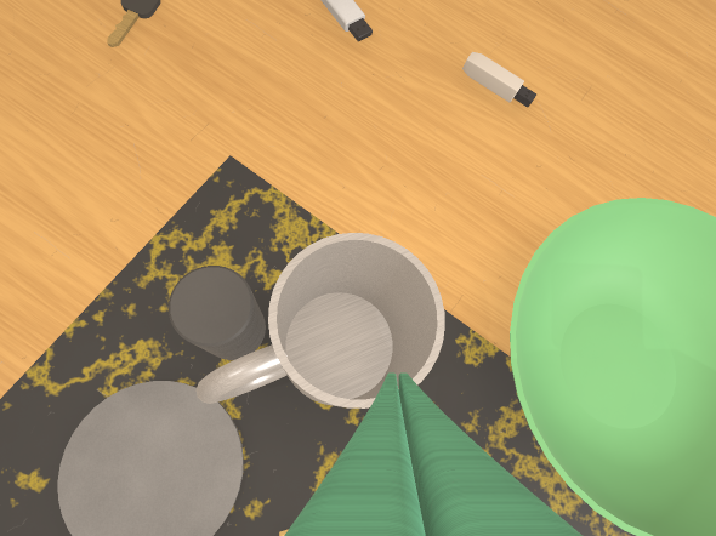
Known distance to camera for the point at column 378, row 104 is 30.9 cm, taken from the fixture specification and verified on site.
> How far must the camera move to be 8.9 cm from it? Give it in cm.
22
